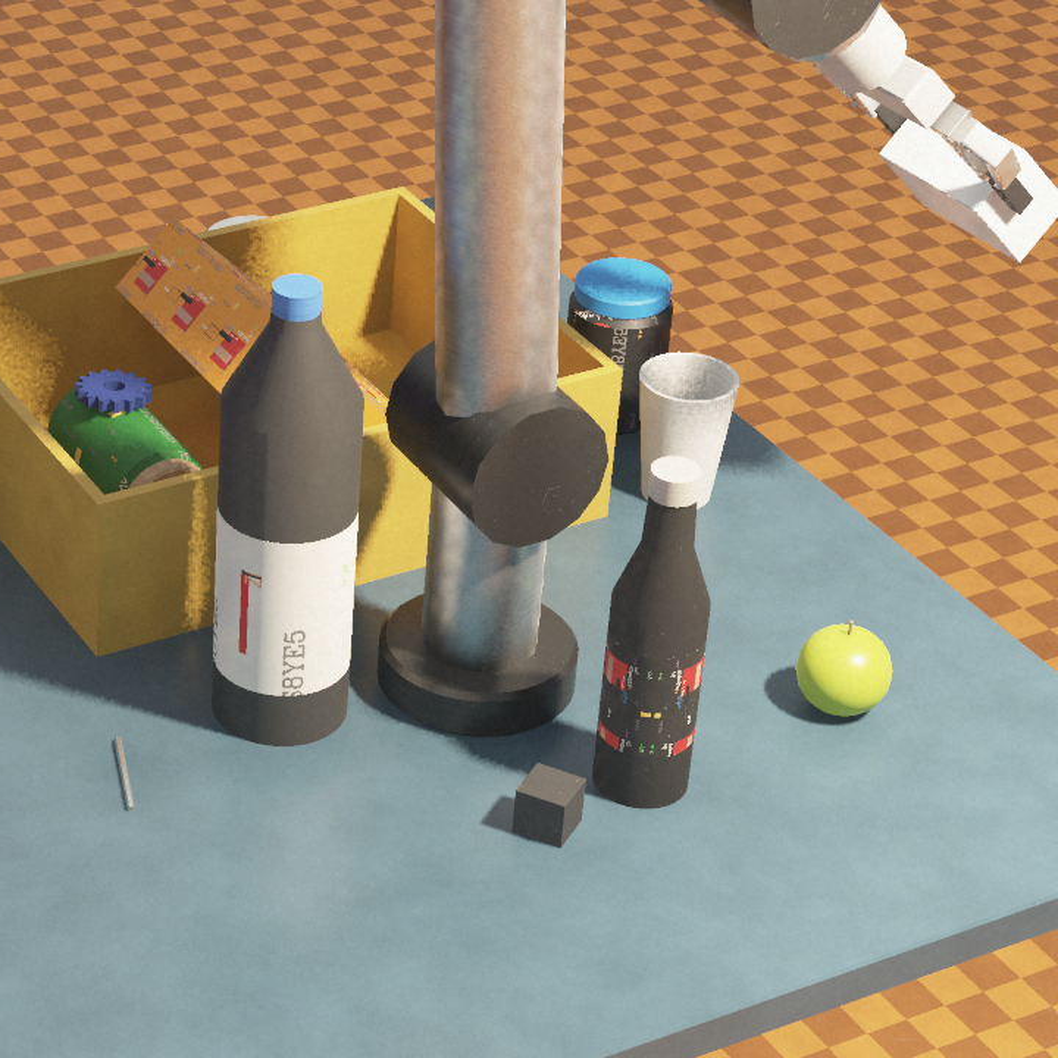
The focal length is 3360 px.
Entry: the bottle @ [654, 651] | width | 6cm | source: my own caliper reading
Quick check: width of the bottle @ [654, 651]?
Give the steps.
Actual size ~ 6.0 cm (as stated)
Answer: 6.0 cm
